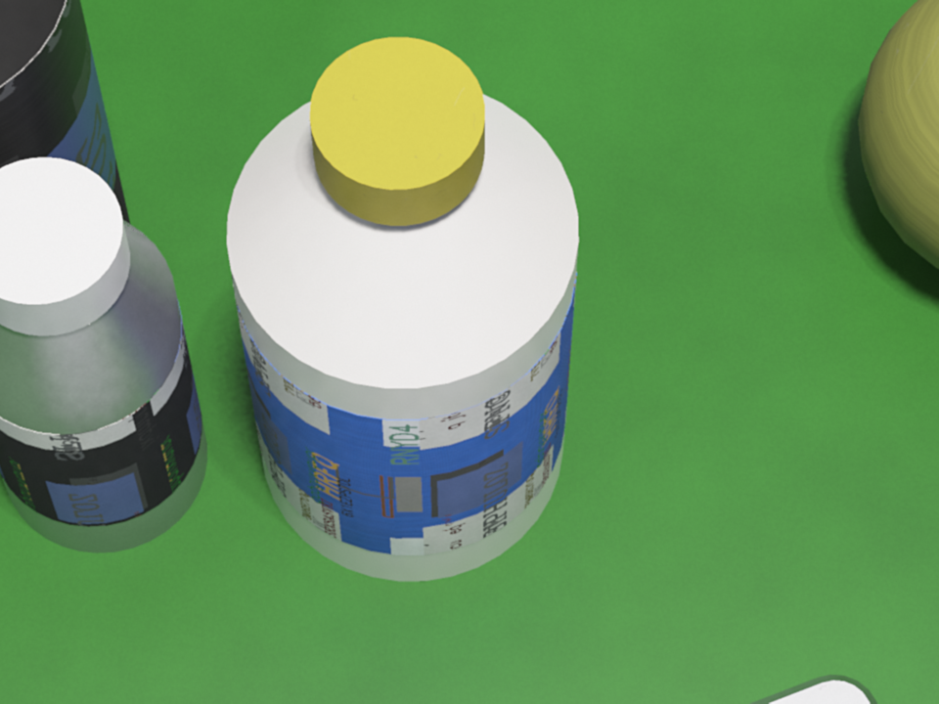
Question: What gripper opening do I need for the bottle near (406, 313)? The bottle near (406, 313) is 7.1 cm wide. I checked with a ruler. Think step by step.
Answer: Actual span ~ 7.1 cm (as stated)
So the width is 7.1 cm.
